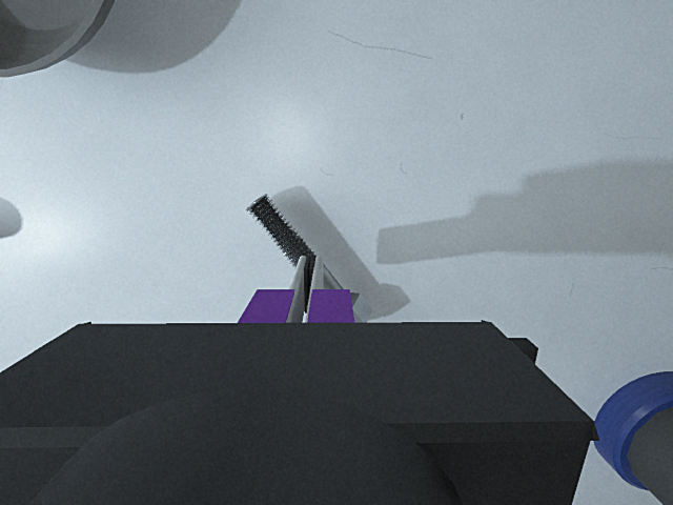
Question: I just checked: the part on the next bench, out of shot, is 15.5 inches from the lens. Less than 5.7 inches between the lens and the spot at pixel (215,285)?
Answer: Nope

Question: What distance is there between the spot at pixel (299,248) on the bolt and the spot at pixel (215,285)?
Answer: 2.7 inches

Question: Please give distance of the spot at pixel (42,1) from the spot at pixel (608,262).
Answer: 13.9 inches

